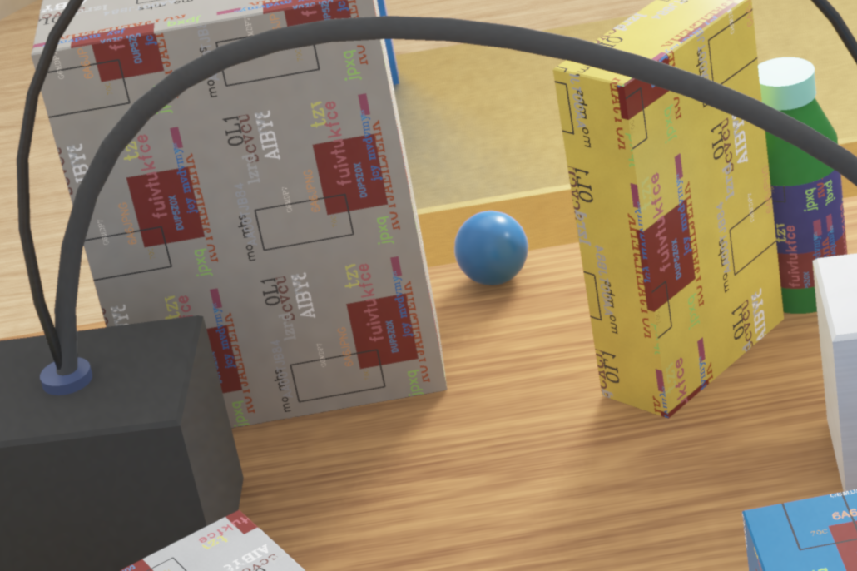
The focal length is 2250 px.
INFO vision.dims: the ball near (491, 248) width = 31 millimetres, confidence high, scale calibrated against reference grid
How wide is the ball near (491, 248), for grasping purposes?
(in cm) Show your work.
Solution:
True size = 3.1 cm (given)
Answer: 3.1 cm
